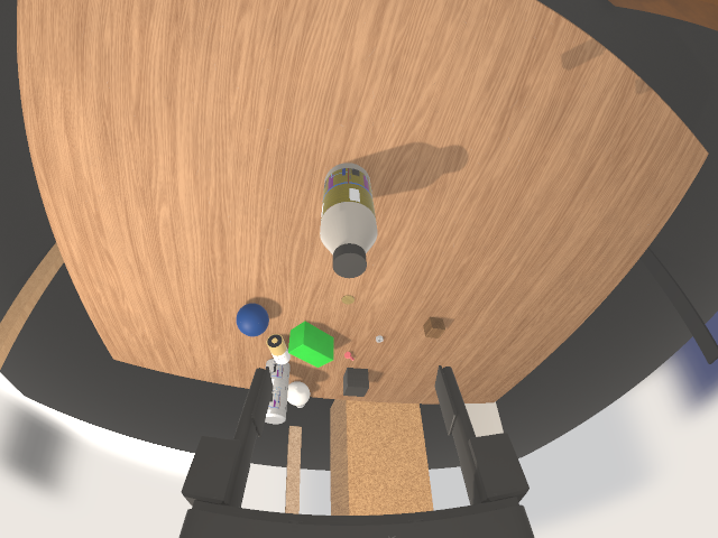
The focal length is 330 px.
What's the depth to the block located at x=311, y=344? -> roughly 556 millimeters
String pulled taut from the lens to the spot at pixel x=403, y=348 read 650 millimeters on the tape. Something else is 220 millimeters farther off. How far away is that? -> 870 millimeters
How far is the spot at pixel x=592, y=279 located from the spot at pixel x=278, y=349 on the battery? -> roughly 630 millimeters
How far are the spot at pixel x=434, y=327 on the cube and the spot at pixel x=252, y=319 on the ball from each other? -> roughly 311 millimeters
